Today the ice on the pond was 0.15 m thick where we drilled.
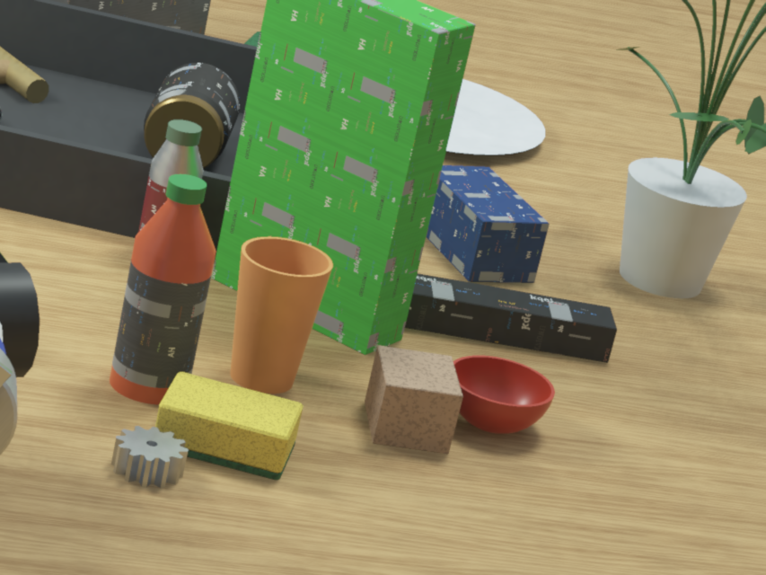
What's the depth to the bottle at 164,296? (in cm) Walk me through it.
Actual size ≈ 6.3 cm
Edges: (127, 281), (207, 296)
Size in the image = √((207 − 127)² + (296 − 281)²) = 81 px
Focal length ≈ 2440 px
Depth = focal length × actual size / size in the image = 2440 × 6.3 / 81 = 189.8 cm
